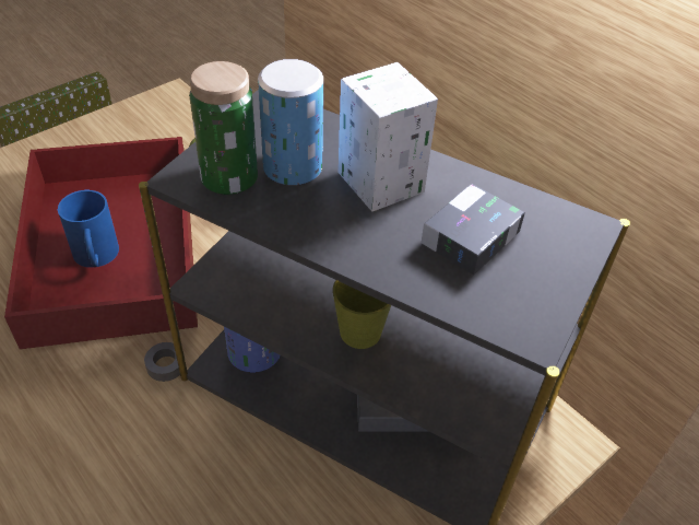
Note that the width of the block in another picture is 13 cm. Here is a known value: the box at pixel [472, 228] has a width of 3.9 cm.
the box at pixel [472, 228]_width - 3.9 cm
